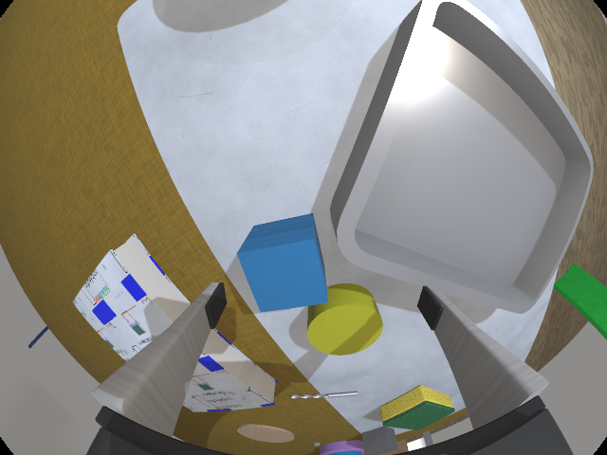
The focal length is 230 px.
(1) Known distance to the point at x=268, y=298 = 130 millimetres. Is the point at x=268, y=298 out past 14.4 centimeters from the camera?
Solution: no
